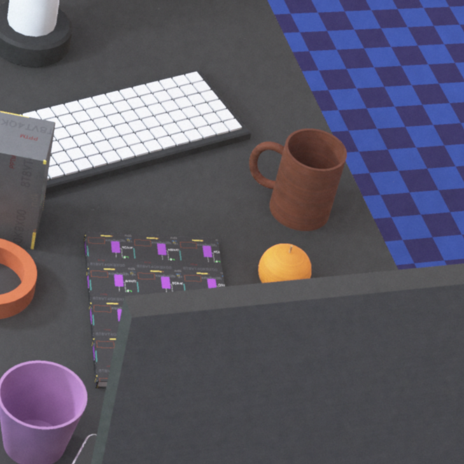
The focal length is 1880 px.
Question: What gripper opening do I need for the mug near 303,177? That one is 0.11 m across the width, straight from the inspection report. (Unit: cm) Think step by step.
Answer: Physical size ≈ 11.0 cm (from the question)
There's nothing to calculate: the width is 11.0 cm.
